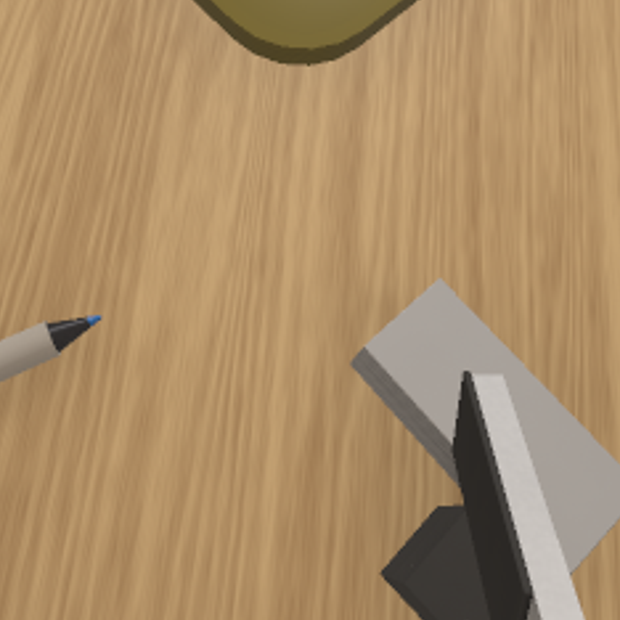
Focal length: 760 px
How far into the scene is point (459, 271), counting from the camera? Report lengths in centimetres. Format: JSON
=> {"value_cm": 29.8}
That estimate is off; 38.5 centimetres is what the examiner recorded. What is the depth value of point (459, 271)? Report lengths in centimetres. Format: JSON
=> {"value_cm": 38.5}
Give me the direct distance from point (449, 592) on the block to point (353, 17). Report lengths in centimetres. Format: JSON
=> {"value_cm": 28.8}
